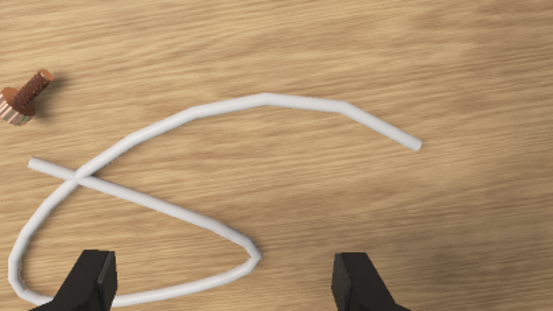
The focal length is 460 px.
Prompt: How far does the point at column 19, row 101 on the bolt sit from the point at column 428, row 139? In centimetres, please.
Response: ~20.8 centimetres

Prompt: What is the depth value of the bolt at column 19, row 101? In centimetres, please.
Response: ~20.6 centimetres

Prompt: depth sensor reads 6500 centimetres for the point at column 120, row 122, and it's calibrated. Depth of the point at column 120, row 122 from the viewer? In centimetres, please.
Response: It looks closer to 22.9 centimetres, so I'd double-check that 6500 centimetres.

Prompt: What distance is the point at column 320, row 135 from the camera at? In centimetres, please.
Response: ~24.4 centimetres

